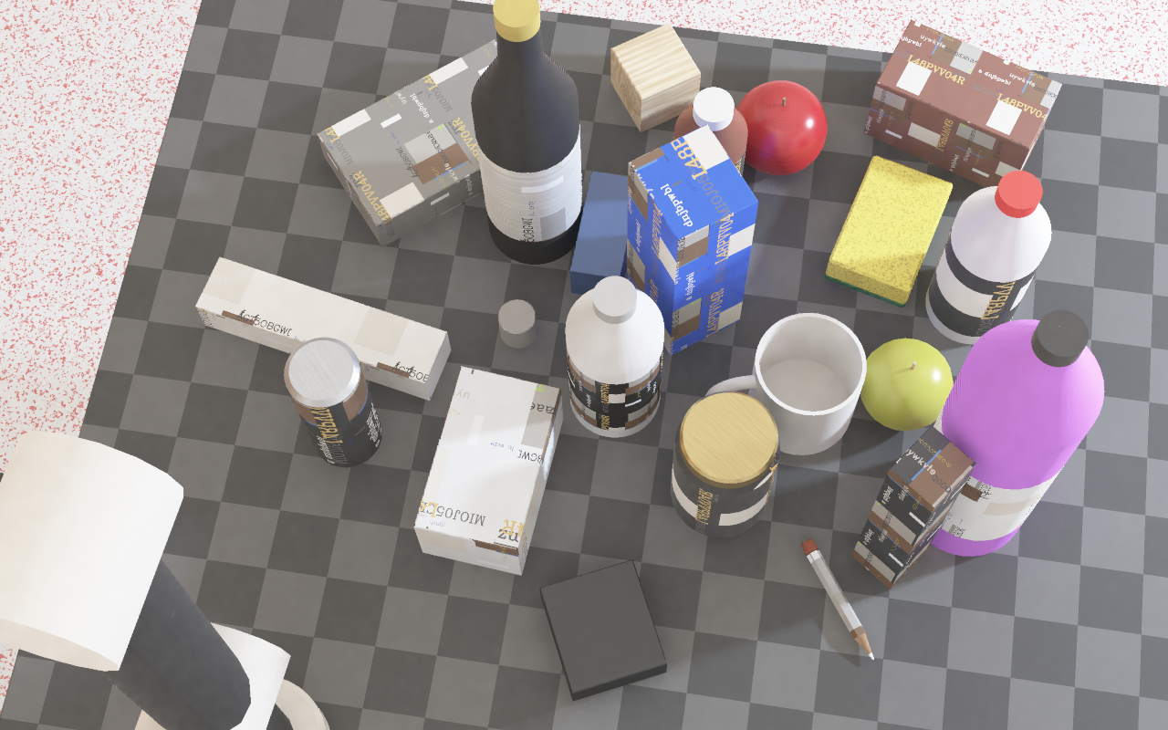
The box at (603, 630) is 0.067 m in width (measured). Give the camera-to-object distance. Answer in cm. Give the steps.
Physical size ≈ 6.7 cm (your figure)
Endpoints: (556, 644), (651, 615)
Size in pixels = √((651 - 556)² + (644 - 615)²) = 99 px
Focal length ≈ 1750 px
Depth = focal length · physical size / size in pixels = 1750 · 6.7 / 99 = 118.4 cm
